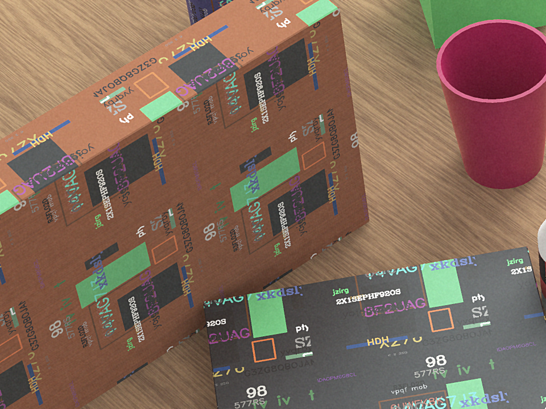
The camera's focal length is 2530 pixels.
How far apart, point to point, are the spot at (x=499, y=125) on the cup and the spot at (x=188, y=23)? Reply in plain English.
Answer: In the real scene, the spot at (x=499, y=125) on the cup and the spot at (x=188, y=23) are separated by 0.3 metres, point to point.
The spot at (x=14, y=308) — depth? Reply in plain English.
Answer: The range from the camera to the spot at (x=14, y=308) is 1.6 metres.
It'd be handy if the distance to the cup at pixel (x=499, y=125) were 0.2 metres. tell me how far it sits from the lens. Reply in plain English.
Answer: The range from the camera to the cup at pixel (x=499, y=125) is 1.7 metres.
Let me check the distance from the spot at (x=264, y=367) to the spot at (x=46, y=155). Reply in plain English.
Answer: Going straight from the spot at (x=264, y=367) to the spot at (x=46, y=155) covers 0.2 metres.
